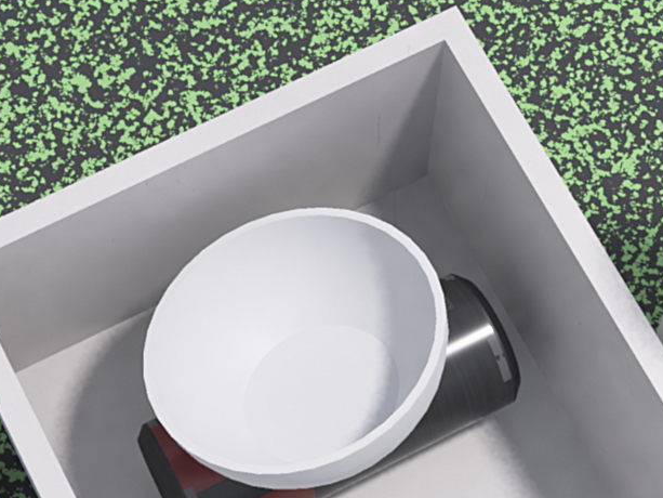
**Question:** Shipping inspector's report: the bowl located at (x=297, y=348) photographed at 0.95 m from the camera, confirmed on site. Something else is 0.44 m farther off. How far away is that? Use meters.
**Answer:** 1.39 m

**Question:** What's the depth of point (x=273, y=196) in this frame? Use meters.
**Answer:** approx. 0.981 m

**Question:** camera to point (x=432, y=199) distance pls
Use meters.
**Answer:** approx. 1.053 m

